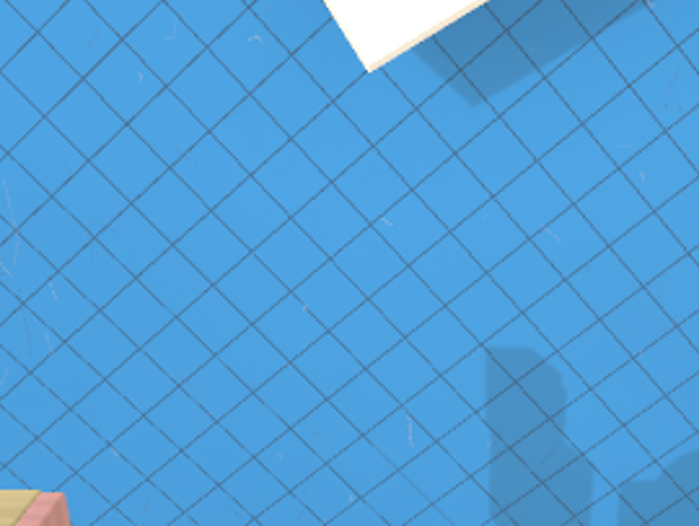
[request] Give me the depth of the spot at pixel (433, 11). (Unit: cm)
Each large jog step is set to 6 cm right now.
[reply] 15 cm
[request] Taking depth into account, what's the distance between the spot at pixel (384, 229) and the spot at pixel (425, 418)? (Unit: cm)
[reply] 5 cm
